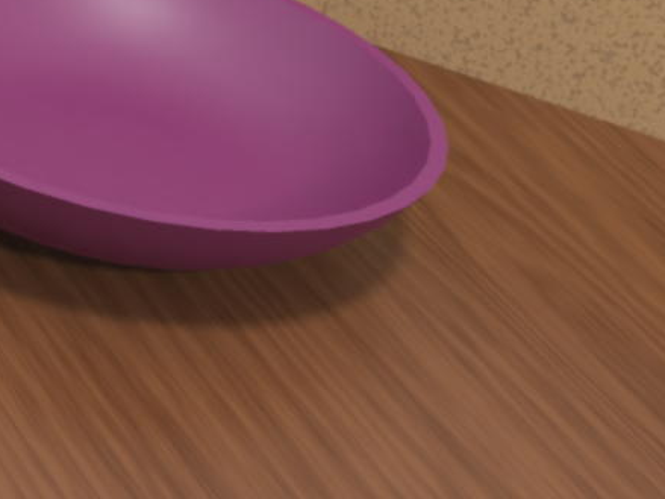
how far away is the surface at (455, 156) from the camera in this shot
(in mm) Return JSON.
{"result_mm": 426}

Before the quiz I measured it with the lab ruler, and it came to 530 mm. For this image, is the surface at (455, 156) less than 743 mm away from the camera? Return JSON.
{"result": true}

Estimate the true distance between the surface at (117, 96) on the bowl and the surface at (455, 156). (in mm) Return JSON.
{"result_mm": 86}

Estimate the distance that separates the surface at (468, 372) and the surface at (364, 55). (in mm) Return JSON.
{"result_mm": 91}

